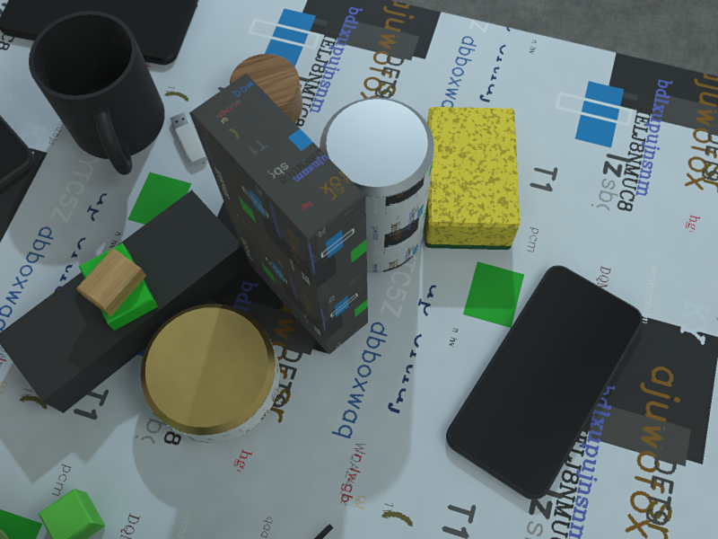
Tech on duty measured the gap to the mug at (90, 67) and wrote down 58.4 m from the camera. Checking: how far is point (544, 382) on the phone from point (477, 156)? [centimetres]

15.8 centimeters

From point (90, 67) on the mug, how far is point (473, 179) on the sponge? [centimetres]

30 centimeters

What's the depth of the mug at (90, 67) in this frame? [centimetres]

It looks closer to 58.4 centimeters, so I'd double-check that 58.4 m.

